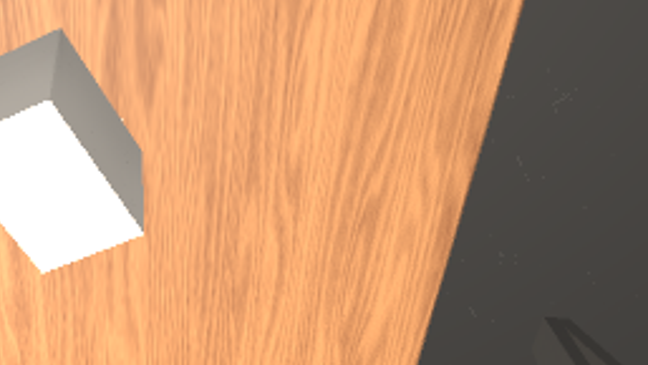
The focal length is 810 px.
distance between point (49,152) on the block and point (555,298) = 1609 mm
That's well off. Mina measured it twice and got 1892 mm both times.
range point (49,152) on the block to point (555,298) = 1892 mm
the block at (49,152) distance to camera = 319 mm
